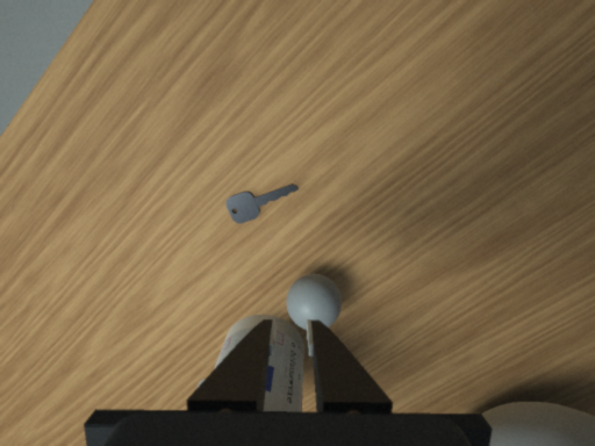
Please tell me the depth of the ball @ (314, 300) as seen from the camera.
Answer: 8 inches
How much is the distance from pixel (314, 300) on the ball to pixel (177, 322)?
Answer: 5.1 inches
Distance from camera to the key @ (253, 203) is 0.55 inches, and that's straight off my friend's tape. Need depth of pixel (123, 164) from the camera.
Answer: 8.3 inches
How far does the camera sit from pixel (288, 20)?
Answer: 7 inches
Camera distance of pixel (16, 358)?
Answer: 11 inches
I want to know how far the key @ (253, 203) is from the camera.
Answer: 0.55 inches can't be right. It looks like about 8.5 inches.
